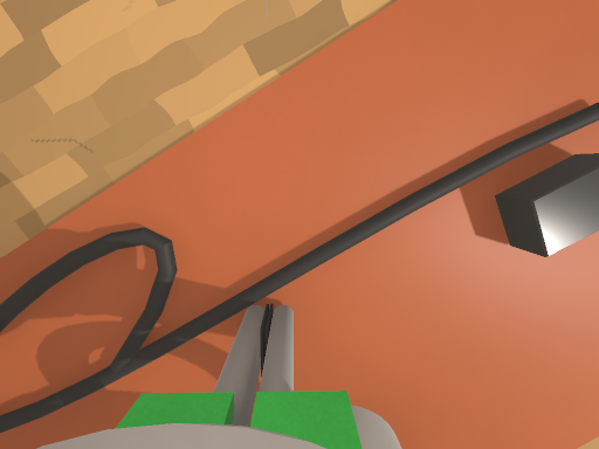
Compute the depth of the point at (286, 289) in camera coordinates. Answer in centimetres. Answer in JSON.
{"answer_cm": 10.2}
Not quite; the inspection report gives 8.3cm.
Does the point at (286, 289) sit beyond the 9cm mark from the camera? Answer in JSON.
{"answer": false}
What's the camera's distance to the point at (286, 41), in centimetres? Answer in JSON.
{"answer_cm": 6.9}
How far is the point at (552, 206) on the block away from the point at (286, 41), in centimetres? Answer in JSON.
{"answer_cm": 8.6}
